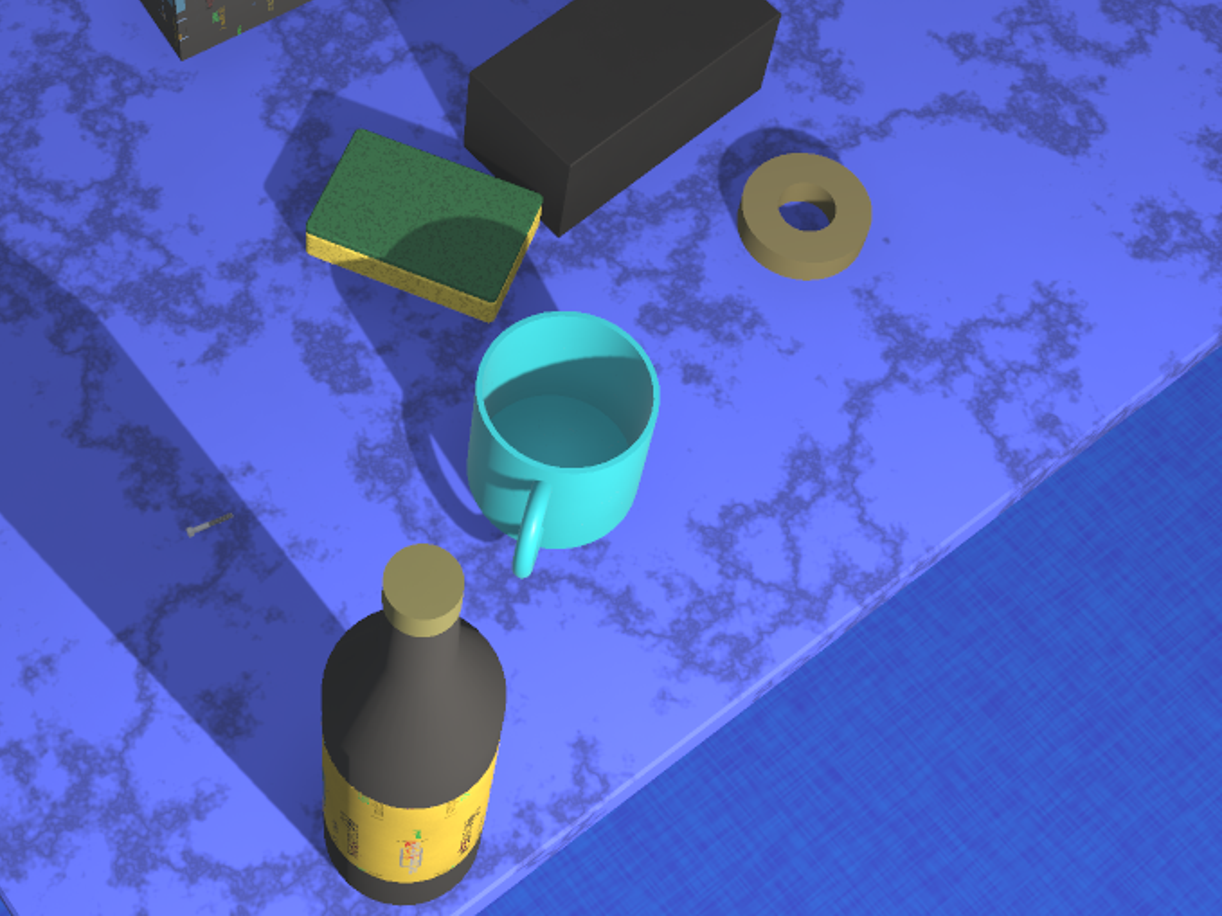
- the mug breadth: 8.7 centimetres.
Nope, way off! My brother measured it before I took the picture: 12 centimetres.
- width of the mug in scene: 12 centimetres.
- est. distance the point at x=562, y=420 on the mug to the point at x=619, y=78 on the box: 26.2 centimetres.
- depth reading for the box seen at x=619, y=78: 167.8 centimetres.
